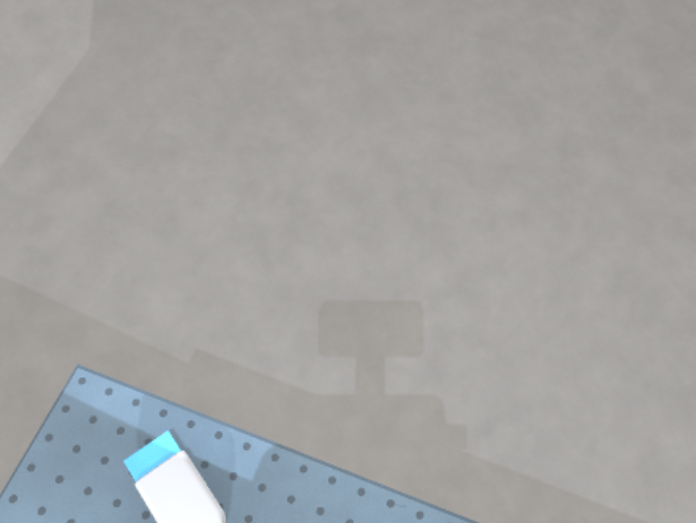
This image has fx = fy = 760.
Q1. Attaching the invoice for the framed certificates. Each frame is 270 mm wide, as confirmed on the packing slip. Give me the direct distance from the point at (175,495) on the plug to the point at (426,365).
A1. 881 mm

